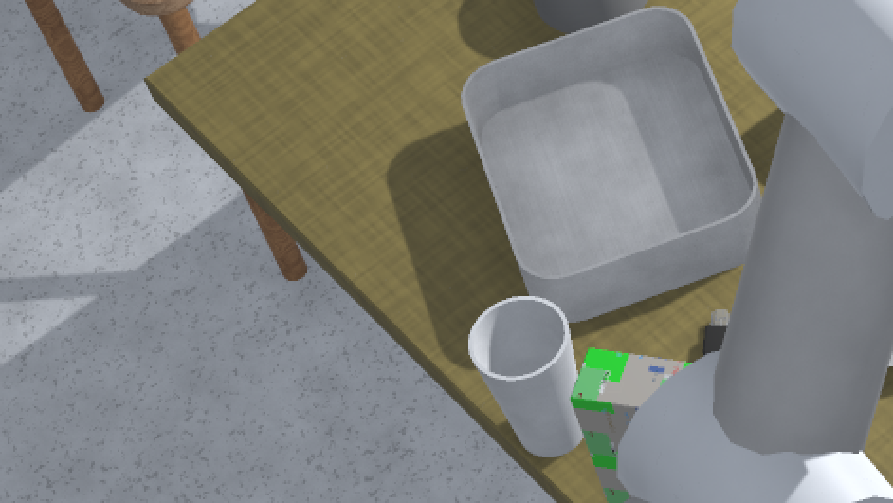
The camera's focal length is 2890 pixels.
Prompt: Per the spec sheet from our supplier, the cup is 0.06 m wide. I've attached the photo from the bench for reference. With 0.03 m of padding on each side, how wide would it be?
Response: 0.12 m

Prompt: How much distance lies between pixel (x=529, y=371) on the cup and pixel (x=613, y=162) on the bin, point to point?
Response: Roughly 0.21 m

